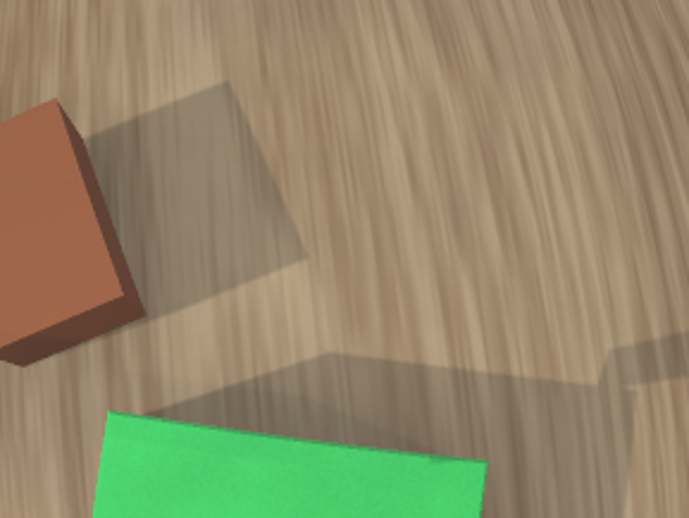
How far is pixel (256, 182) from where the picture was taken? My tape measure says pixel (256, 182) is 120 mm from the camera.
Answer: 120 mm
